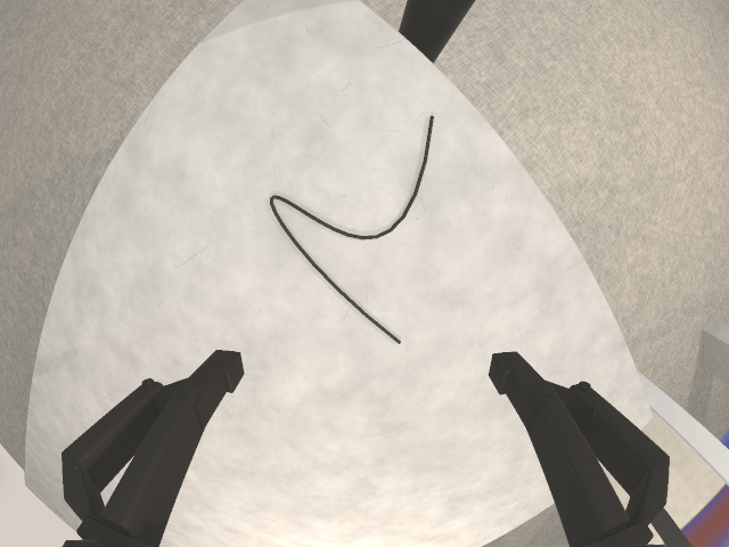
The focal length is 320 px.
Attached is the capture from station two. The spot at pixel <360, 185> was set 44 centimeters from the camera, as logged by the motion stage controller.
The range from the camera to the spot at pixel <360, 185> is 44 centimeters.
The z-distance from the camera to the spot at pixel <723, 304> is 150.3 centimeters.
